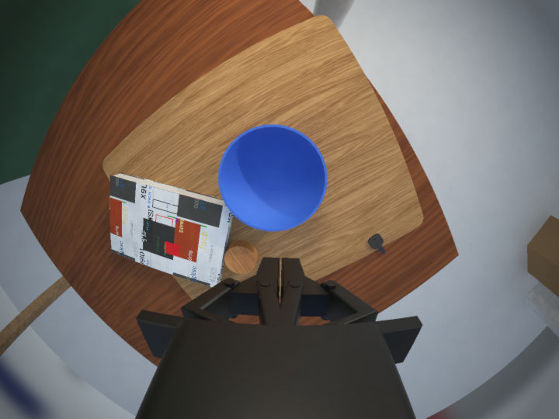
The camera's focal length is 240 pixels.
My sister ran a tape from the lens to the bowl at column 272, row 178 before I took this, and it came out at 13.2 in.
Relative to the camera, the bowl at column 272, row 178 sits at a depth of 13.2 in.
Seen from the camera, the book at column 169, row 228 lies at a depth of 13.4 in.
